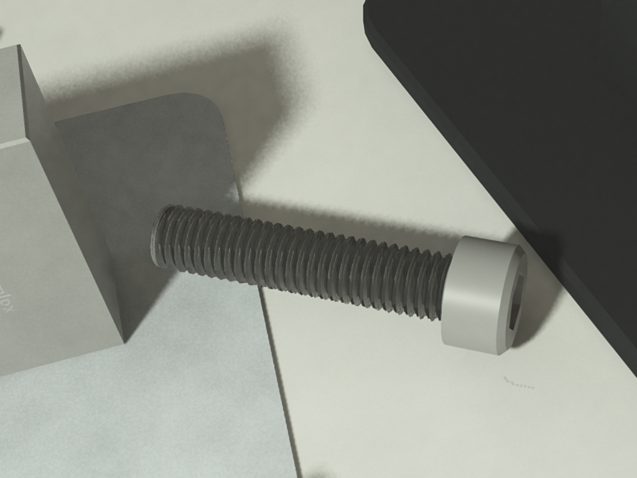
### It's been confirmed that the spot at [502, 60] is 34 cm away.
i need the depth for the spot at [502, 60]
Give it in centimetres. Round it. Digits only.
34

